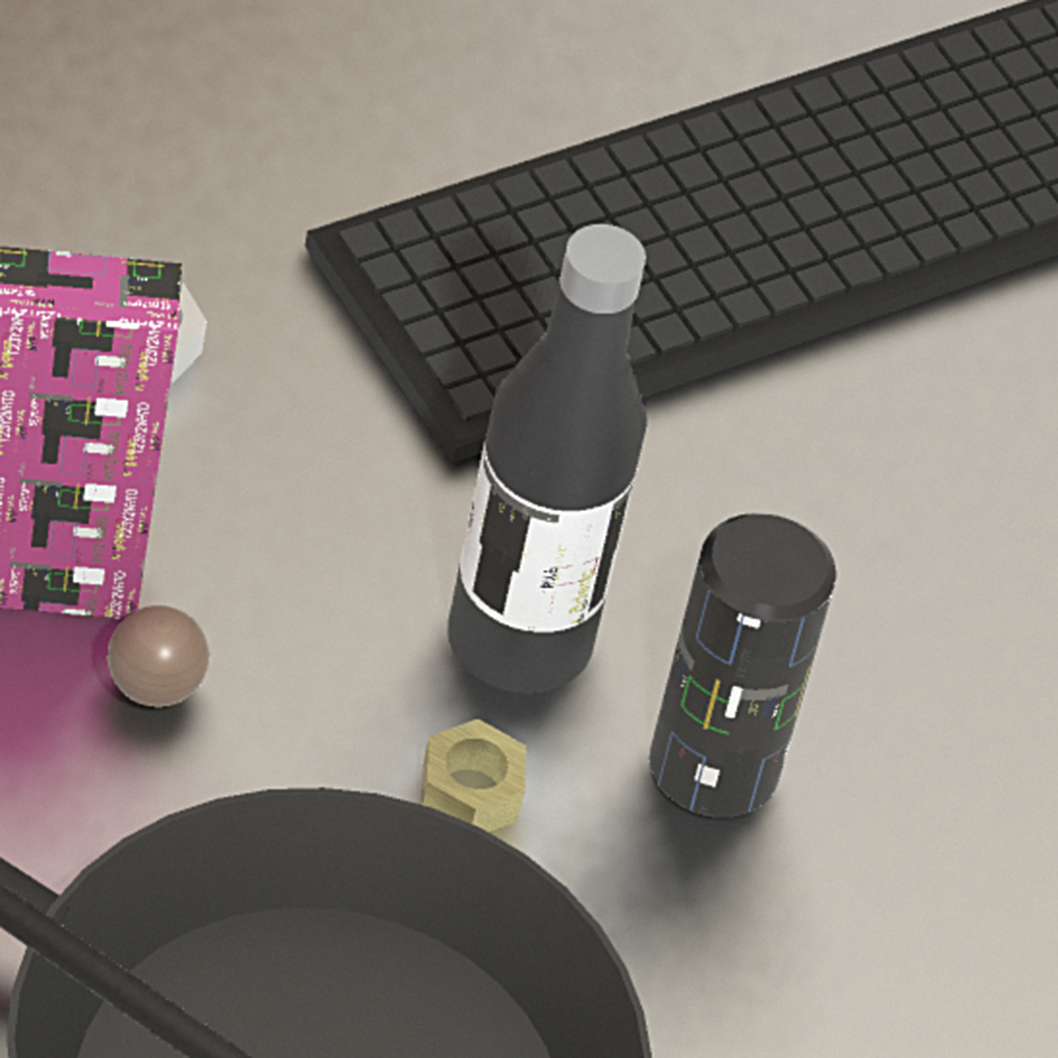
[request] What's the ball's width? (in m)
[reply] 0.04 meters
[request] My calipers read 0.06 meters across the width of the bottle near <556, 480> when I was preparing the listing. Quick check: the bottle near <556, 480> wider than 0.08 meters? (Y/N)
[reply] N
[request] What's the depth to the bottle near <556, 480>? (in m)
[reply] 2.29 meters
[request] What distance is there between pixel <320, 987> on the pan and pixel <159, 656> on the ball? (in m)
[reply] 0.15 meters
